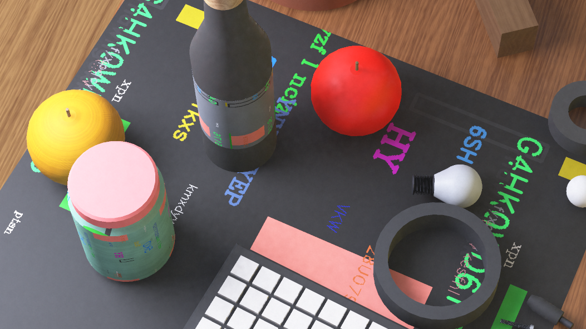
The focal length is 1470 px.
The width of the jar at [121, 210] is 68 millimetres.
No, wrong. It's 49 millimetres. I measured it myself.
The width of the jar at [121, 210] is 49 millimetres.
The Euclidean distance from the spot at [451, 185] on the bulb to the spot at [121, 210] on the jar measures 188 millimetres.
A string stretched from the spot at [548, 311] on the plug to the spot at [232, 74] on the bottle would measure 215 millimetres.
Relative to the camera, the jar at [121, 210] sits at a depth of 749 millimetres.
